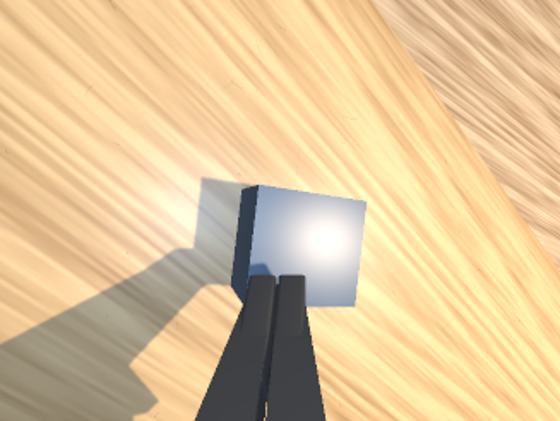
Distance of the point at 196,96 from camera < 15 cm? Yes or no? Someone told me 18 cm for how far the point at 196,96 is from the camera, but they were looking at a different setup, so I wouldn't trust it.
yes
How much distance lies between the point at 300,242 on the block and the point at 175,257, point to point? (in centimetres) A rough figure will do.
5 cm
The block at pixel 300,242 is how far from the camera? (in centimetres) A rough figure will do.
11 cm
